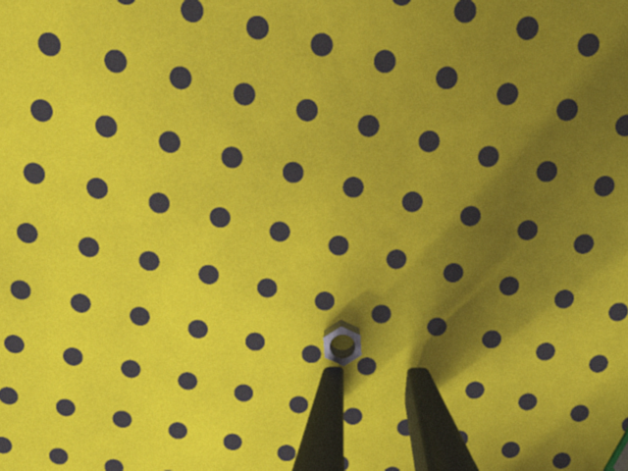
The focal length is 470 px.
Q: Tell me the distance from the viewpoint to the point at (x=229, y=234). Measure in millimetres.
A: 122 mm
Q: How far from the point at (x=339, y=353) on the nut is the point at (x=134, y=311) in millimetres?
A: 55 mm
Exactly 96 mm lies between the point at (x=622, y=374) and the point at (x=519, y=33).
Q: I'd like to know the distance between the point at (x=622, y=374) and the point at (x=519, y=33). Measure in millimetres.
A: 96 mm
